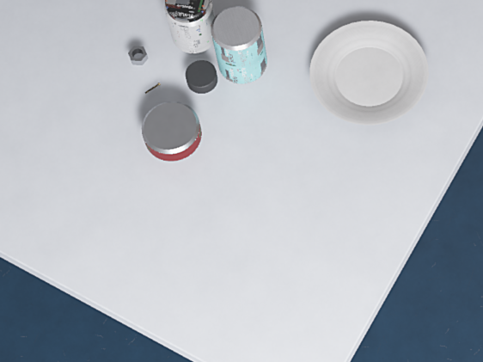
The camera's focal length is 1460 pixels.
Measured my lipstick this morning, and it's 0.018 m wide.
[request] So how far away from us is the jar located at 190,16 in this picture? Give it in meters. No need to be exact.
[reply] 2.1 m
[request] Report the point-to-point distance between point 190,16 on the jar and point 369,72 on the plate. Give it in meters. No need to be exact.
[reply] 0.3 m
